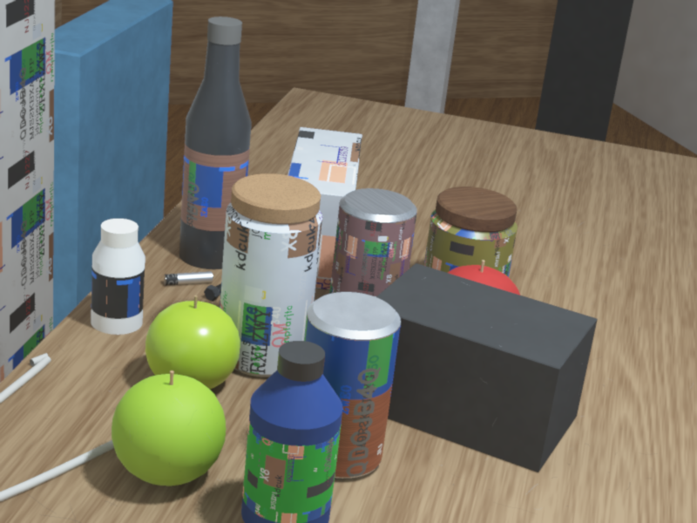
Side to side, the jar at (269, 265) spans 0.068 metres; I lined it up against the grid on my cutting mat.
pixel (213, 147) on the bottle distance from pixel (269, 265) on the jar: 0.189 metres
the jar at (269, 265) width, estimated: 0.068 metres
